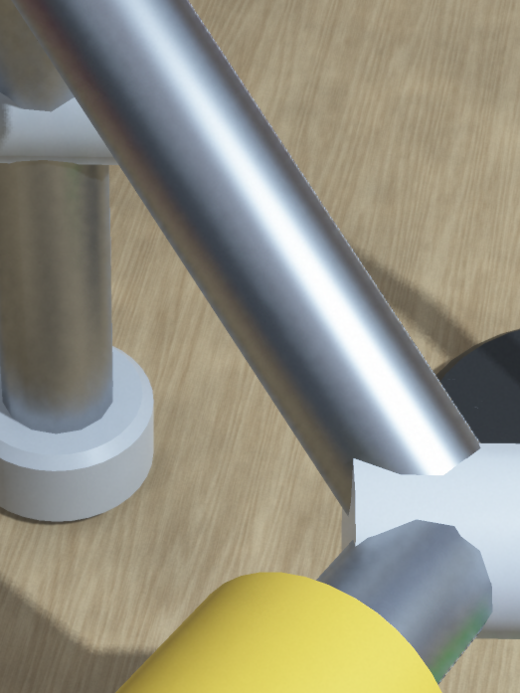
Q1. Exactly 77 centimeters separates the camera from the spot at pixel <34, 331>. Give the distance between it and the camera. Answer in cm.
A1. That's 77 centimeters.

